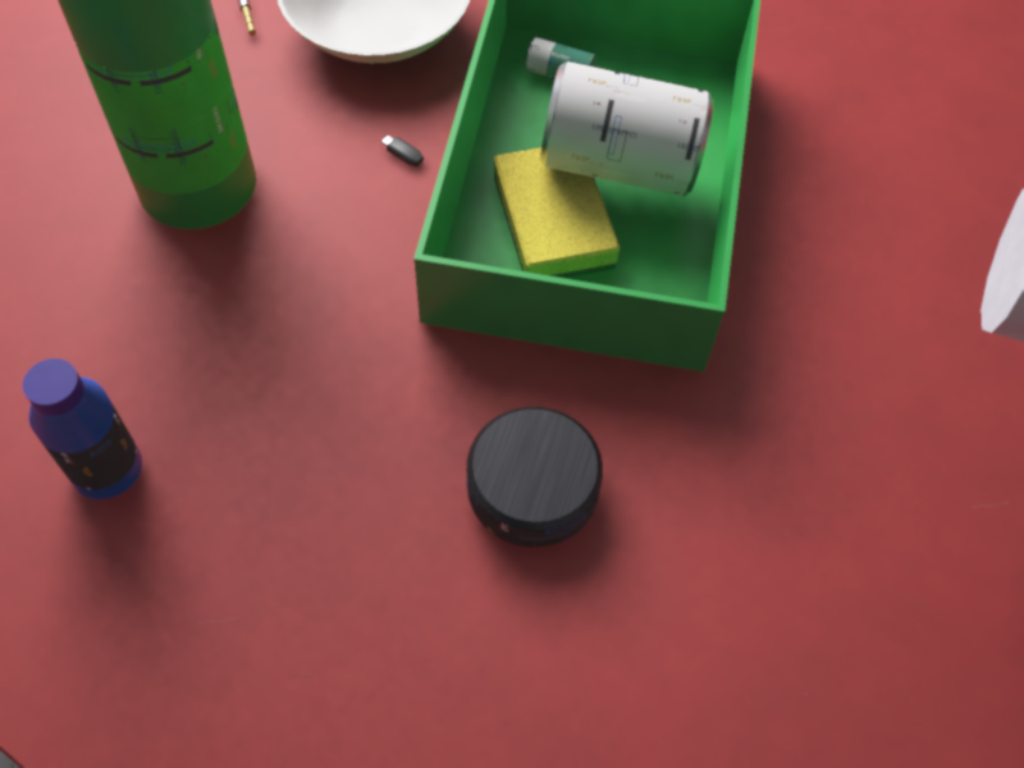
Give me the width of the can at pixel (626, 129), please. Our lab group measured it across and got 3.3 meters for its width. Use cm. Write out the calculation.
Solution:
3.3 meters can't be right, so I'll go by the picture.
Distance ~ 78.4 cm
Edges: (616, 180), (638, 76)
Span in pixels = sqrt((638 - 616)**2 + (180 - 76)**2) = 106 px
Focal length ~ 1130 px
Physical span = distance * span in pixels / focal length = 78.4 * 106 / 1130 = 7.4 cm
